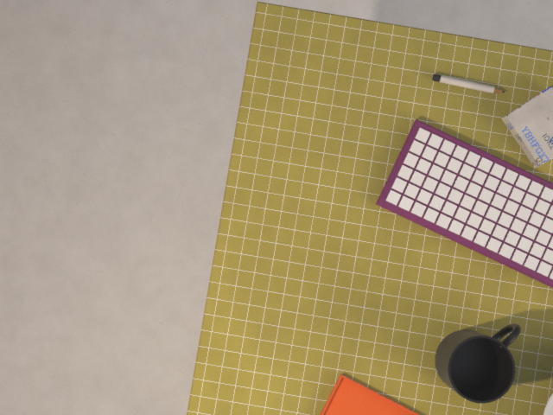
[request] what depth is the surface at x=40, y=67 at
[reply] I'd estimate 2.01 metres.
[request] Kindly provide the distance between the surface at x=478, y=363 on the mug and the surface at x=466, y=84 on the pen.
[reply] Estimated: 0.39 metres.
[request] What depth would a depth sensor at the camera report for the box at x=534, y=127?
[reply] About 1.33 metres.
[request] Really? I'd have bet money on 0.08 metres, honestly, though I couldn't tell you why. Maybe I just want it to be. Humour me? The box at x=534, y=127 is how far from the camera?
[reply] 1.33 metres from the camera.
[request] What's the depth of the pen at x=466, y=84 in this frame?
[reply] The pen at x=466, y=84 sits about 1.35 metres away.
